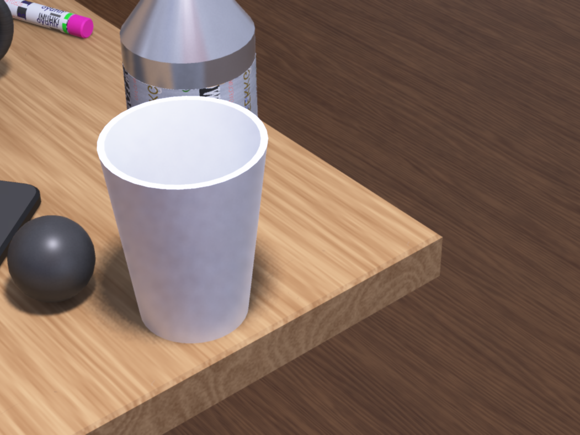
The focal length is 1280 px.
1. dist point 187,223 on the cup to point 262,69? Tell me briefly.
Straight-line distance, point 187,223 on the cup to point 262,69: 195.1 cm.
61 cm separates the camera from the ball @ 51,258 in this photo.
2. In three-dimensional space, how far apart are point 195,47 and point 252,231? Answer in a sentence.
Between point 195,47 and point 252,231, the distance is 9.8 cm.
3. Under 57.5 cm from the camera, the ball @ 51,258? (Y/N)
N
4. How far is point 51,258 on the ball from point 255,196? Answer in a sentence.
Measured in 3D, the distance from point 51,258 on the ball to point 255,196 is 10.8 cm.
